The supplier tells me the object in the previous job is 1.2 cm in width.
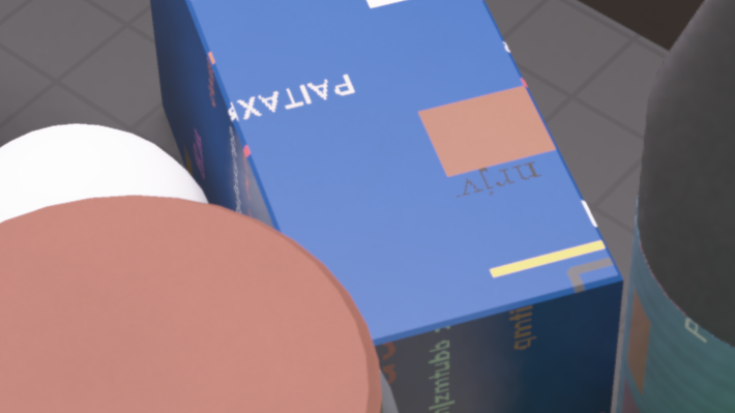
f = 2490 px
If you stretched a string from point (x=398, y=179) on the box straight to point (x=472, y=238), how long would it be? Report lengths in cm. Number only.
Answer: 2
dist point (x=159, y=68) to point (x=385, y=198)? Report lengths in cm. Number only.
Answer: 11.8
